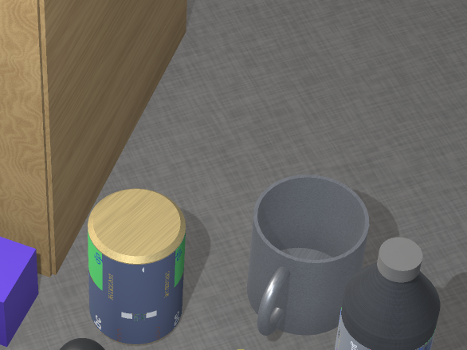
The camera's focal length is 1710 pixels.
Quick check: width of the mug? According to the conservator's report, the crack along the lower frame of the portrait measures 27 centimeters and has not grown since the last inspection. 8.6 centimeters
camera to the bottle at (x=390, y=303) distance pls 119.4 centimeters
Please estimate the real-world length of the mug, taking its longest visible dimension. 12.6 centimeters
